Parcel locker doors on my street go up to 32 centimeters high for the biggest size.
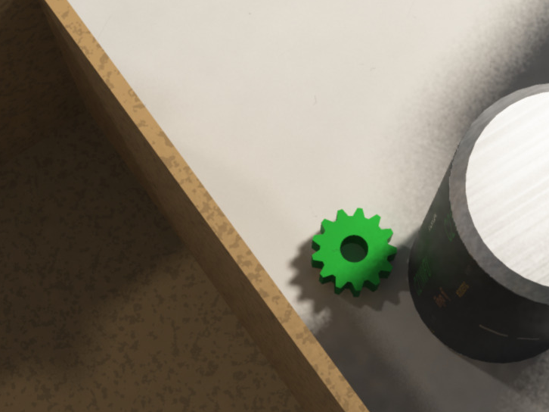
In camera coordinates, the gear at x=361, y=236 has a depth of 45.5 centimeters.
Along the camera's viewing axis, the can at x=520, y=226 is 34.4 centimeters out.
